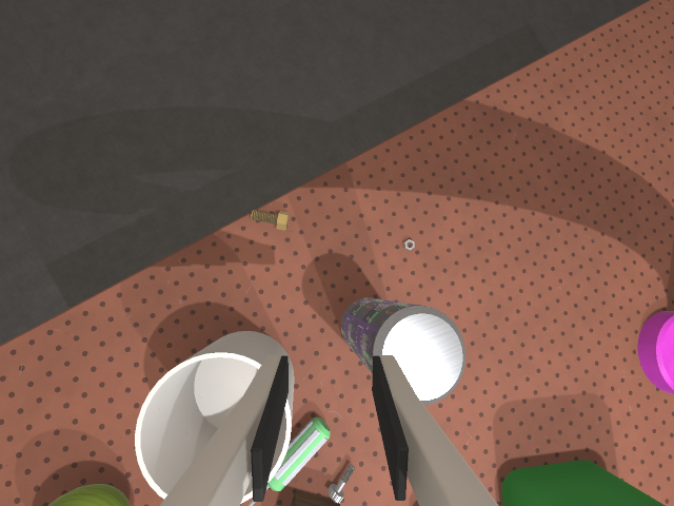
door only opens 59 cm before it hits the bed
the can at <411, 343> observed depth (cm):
16
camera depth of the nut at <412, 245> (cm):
30
